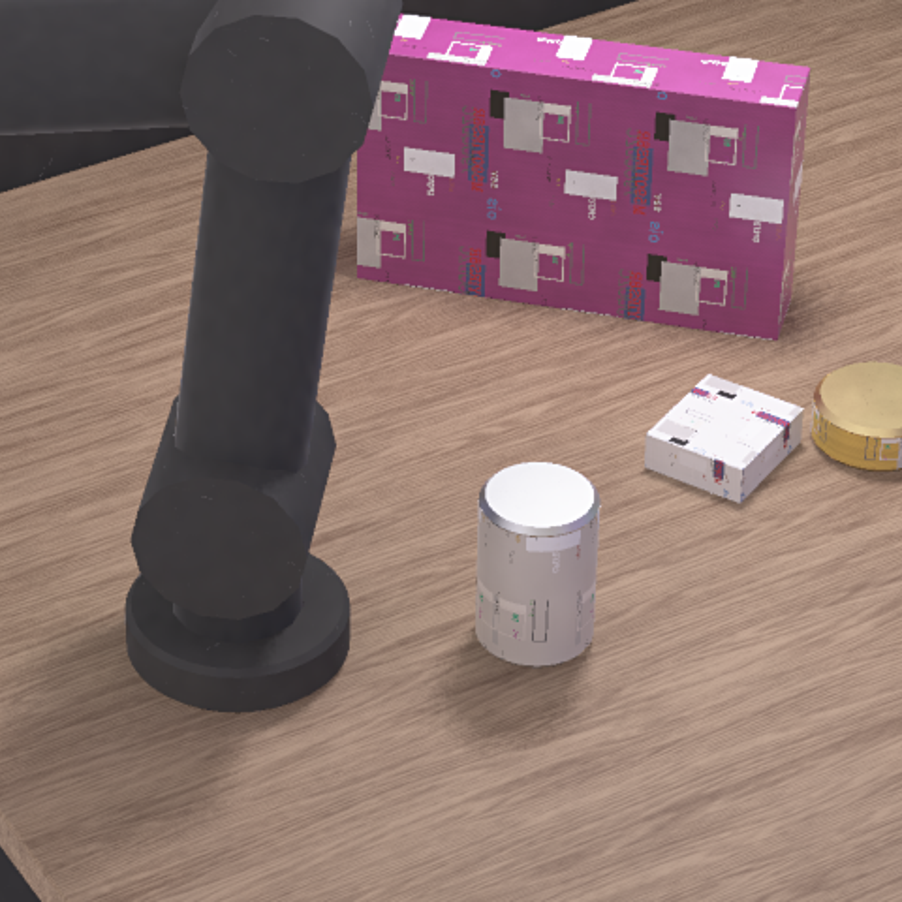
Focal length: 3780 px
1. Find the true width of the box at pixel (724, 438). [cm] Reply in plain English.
For the box at pixel (724, 438), the width is 8 cm.
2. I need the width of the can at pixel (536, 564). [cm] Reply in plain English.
For the can at pixel (536, 564), the width is 7 cm.
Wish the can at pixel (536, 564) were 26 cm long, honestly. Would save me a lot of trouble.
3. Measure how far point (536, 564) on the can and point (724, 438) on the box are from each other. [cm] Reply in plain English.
Between point (536, 564) on the can and point (724, 438) on the box, the distance is 25 cm.
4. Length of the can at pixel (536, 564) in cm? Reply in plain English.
The span of the can at pixel (536, 564) along its longest direction is 13 cm.
